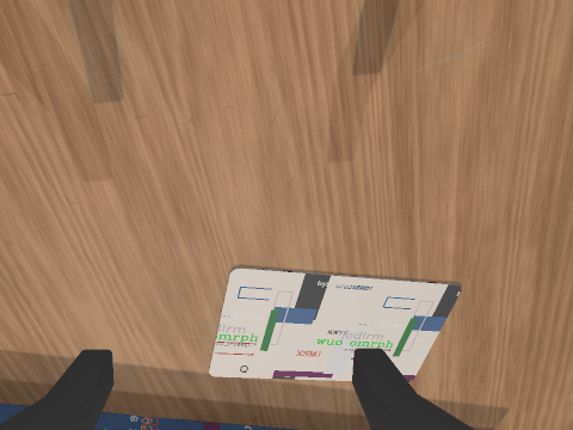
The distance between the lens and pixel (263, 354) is 7.5 inches.
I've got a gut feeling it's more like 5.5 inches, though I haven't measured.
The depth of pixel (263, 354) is 7.5 inches.
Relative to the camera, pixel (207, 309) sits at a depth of 6.9 inches.
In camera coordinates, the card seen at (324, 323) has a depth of 7.4 inches.
